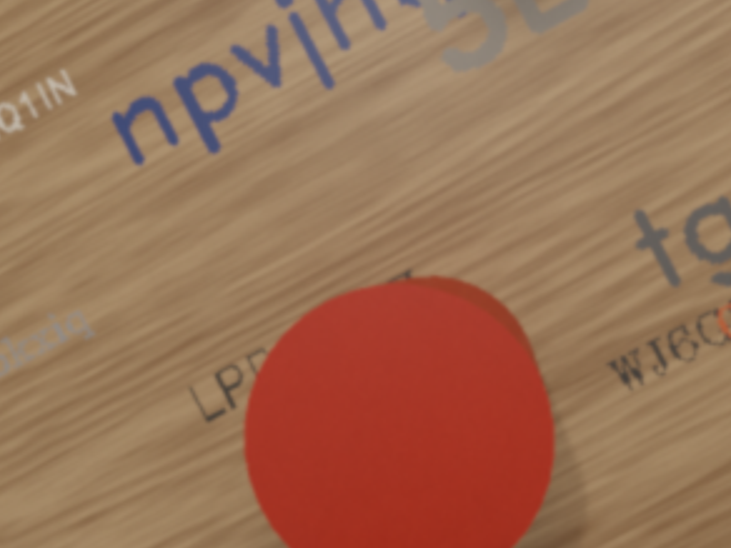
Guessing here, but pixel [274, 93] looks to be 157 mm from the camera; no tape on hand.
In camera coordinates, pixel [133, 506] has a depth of 189 mm.
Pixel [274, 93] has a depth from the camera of 185 mm.
